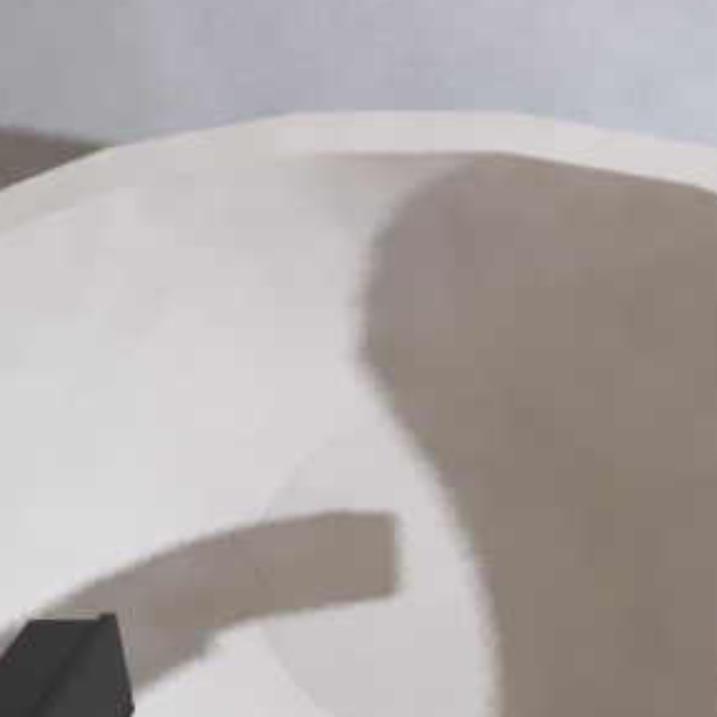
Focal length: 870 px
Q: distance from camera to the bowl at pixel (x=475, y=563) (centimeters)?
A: The depth is 14.6 centimetres.
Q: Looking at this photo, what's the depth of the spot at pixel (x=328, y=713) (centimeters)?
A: Around 16.4 centimetres.
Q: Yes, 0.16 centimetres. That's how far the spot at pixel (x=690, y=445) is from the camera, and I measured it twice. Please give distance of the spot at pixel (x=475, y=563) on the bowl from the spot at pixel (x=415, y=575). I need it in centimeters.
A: Close to 1 centimetre.
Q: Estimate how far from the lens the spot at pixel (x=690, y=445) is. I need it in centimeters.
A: About 12.9 centimetres, going by the photo. Is 0.16 centimetres a typo?
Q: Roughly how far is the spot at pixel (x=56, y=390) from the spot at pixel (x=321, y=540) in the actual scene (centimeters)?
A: Estimated: 5.2 centimetres.
